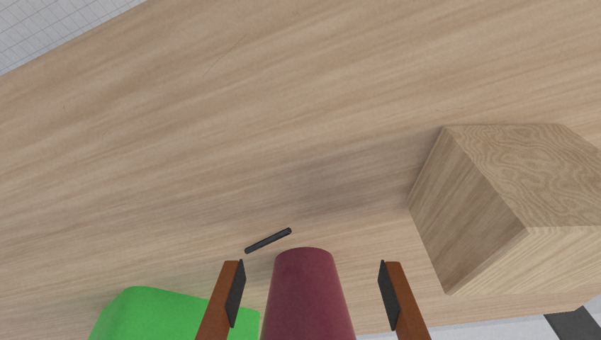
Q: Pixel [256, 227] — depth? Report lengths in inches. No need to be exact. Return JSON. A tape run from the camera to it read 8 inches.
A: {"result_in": 8}
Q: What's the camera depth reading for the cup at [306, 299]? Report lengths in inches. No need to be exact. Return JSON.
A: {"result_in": 8}
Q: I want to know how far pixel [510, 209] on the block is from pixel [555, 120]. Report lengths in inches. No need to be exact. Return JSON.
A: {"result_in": 3}
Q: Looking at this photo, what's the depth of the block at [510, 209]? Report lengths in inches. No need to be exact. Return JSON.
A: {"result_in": 4}
